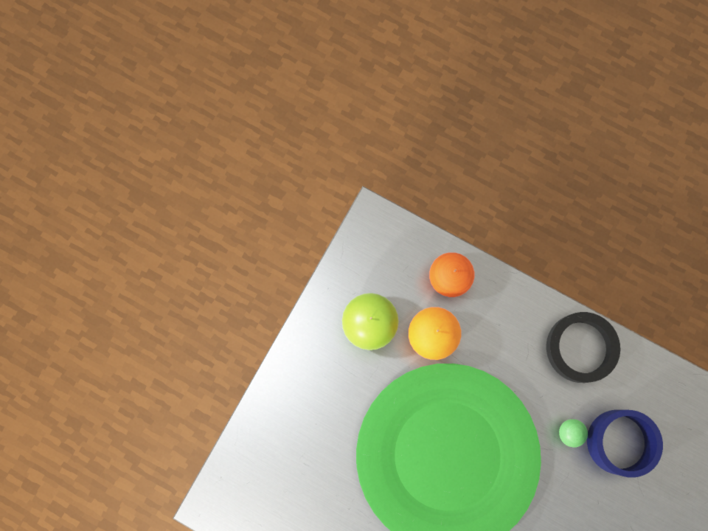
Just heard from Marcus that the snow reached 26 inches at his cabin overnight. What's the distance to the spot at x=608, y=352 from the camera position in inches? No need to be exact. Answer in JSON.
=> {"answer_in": 47}
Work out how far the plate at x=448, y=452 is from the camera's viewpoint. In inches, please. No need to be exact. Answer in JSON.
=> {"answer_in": 46}
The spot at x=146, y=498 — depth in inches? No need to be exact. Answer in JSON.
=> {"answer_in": 74}
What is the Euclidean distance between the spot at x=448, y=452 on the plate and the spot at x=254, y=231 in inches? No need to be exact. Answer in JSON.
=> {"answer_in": 38}
